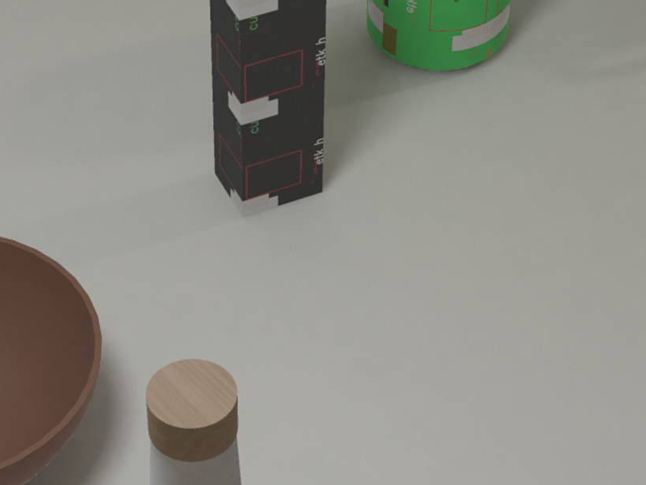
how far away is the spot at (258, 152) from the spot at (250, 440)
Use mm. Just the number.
158

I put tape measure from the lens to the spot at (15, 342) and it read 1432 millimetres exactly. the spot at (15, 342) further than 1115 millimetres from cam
Yes

